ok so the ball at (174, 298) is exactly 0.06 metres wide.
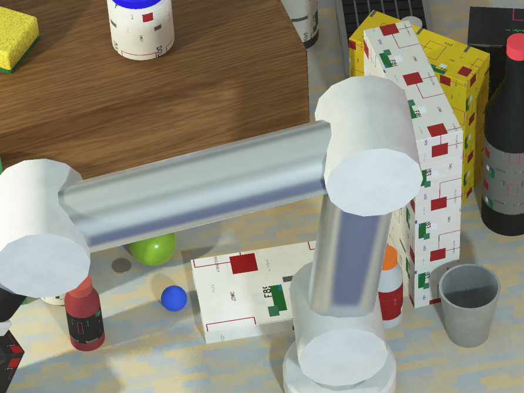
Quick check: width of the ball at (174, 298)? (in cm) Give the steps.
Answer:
Physical size = 6.0 cm (given)
No estimate is needed, so the answer is 6.0 cm.
